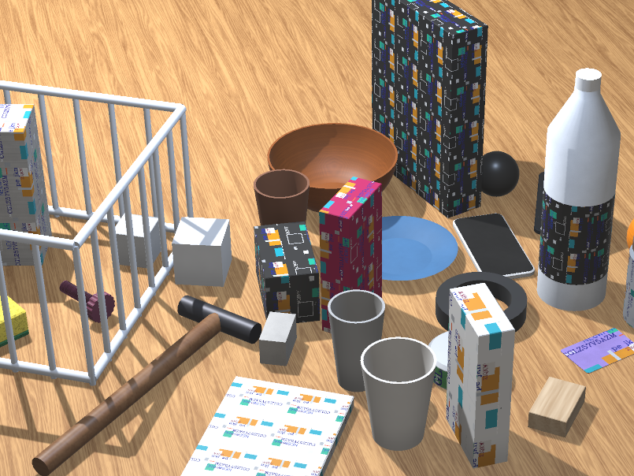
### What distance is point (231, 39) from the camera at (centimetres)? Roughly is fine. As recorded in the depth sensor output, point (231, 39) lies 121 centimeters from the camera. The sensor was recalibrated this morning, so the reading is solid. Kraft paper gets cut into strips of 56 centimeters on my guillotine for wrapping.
121

